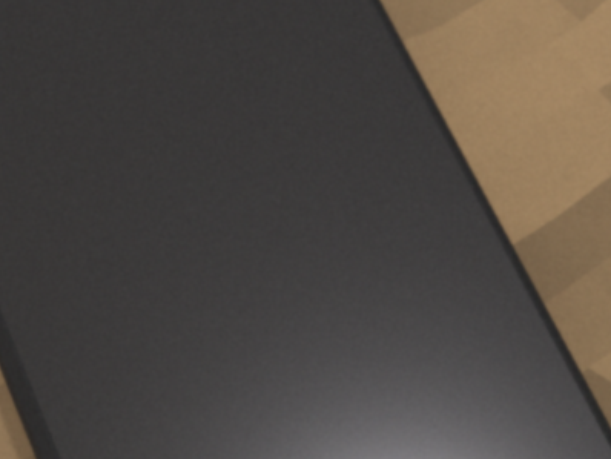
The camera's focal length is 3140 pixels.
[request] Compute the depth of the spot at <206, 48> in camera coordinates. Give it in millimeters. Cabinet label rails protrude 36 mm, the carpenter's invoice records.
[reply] 450
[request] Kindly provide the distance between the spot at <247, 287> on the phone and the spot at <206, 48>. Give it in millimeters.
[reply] 43
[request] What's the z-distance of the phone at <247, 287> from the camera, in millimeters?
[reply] 423
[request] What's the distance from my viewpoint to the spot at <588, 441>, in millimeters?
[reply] 408
